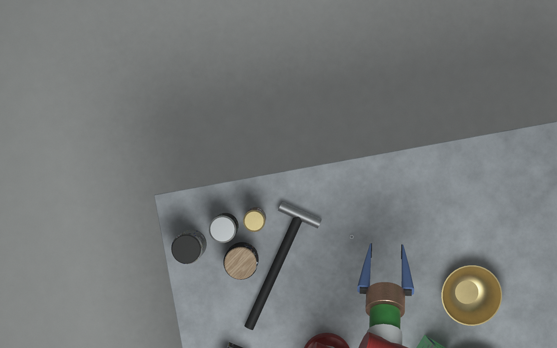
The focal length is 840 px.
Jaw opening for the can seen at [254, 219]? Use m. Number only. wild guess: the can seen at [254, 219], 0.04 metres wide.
0.05

